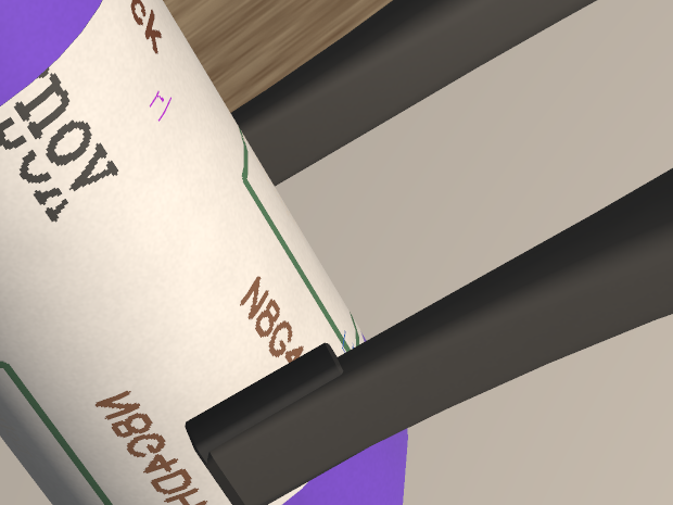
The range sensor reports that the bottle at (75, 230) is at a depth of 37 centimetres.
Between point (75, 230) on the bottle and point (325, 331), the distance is 5.9 centimetres.
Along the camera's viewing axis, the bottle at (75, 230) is 37 centimetres out.
